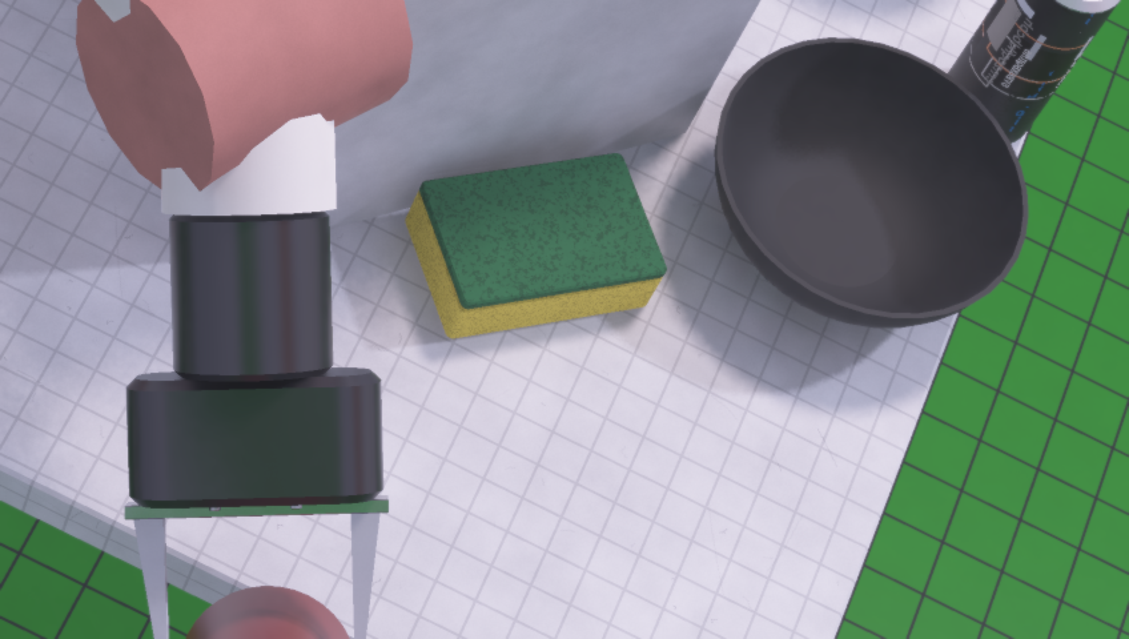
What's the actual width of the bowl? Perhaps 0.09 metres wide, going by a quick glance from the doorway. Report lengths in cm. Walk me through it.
Depth ≈ 178.6 cm
Edge pixels: (721, 112), (1015, 259)
Apparent size = sqrt((1015 - 721)^2 + (259 - 112)^2) = 329 px
Focal length ≈ 3510 px
Real size = depth * apparent size / focal length = 178.6 * 329 / 3510 = 16.7 cm
